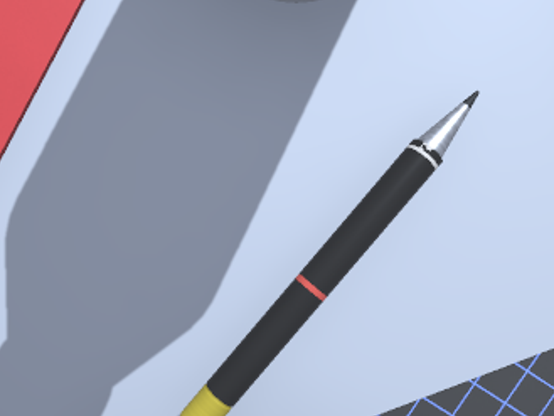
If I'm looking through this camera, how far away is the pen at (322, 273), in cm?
16cm

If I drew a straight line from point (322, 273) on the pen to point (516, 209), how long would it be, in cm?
7cm

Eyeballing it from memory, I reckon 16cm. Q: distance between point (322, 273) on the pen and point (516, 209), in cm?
7cm

